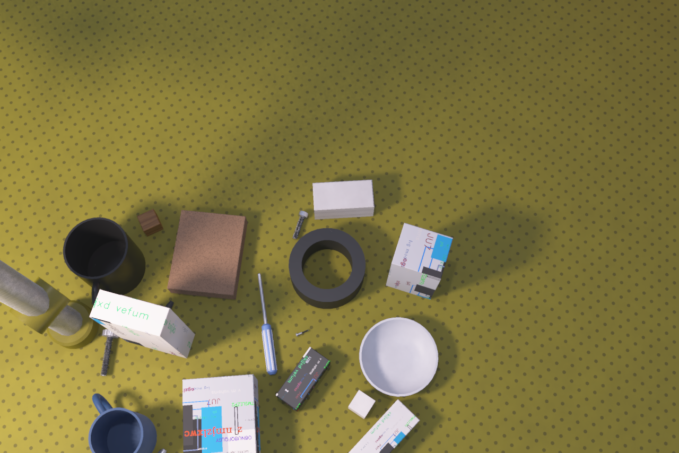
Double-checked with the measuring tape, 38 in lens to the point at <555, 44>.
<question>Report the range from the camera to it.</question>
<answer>38 in</answer>
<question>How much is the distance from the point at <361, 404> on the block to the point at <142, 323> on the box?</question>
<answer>about 9.7 in</answer>
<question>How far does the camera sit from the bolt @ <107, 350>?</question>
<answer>about 32.5 in</answer>
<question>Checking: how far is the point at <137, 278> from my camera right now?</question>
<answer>about 33.4 in</answer>
